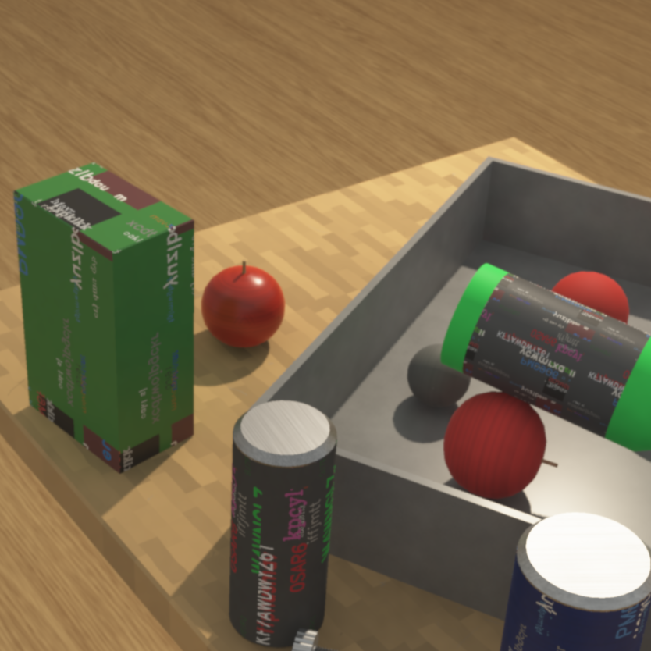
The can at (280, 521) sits 72 centimetres from the camera.
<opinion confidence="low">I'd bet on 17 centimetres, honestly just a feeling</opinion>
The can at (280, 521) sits 72 centimetres from the camera.
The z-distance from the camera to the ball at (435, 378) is 93 centimetres.
